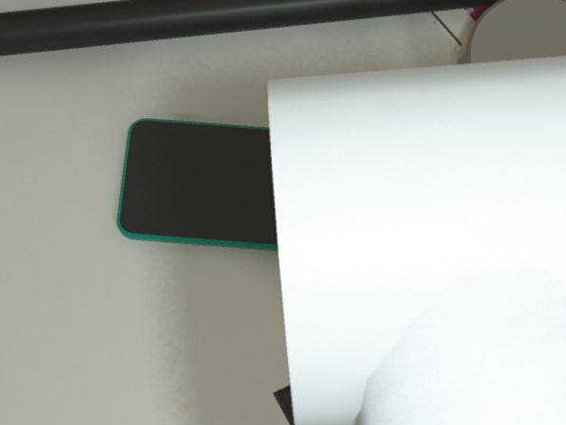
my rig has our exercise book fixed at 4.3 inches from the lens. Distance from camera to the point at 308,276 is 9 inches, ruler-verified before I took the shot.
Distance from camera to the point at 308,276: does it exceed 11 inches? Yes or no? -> no
